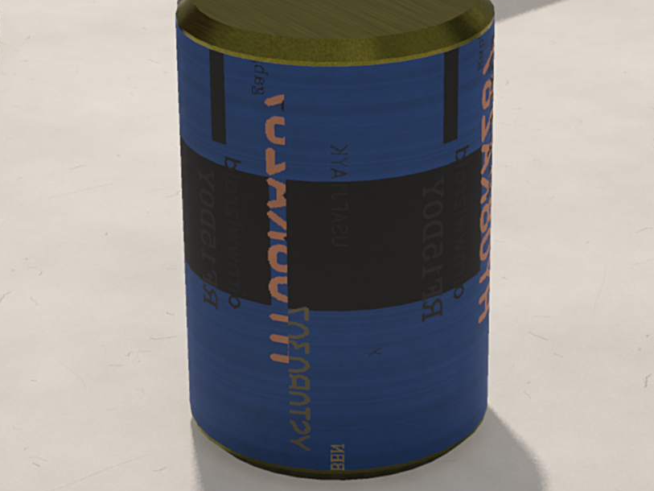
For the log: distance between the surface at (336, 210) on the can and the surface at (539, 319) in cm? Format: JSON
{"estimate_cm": 12.8}
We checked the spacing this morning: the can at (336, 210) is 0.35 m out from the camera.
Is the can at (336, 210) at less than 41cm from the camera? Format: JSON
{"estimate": true}
